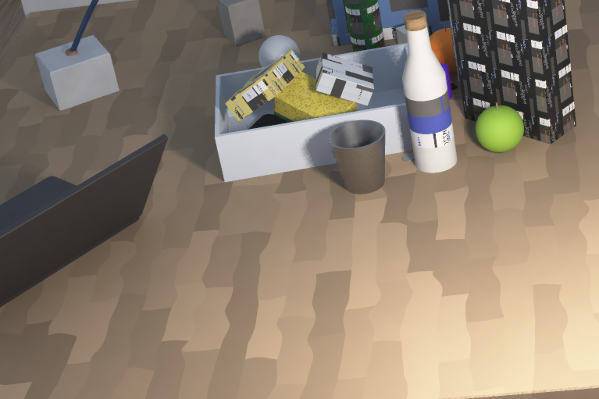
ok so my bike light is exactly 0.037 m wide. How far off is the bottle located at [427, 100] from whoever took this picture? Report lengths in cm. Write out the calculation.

Real size ≈ 5.8 cm
Opposite edges: (405, 94), (446, 88)
Size in the image = √((446 − 405)² + (94 − 88)²) = 41 px
Focal length ≈ 1520 px
Depth = focal length × real size ÷ size in the image = 1520 × 5.8 ÷ 41 = 215.0 cm
